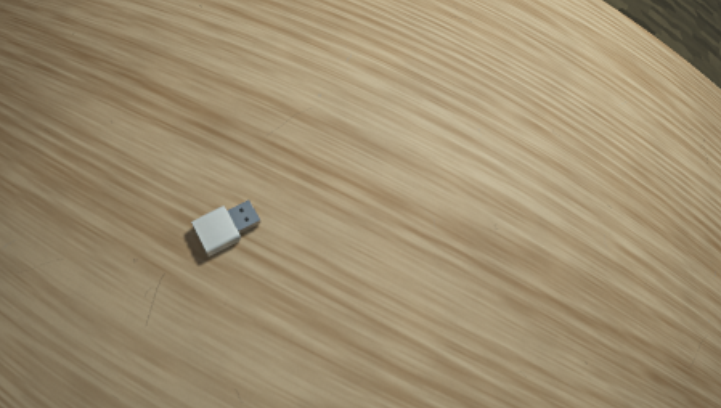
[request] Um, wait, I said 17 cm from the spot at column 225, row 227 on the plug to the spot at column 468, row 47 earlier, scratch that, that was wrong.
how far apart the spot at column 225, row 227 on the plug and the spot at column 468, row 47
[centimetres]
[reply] They're about 19.7 cm apart.
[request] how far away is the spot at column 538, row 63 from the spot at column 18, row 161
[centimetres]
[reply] approx 33.2 cm
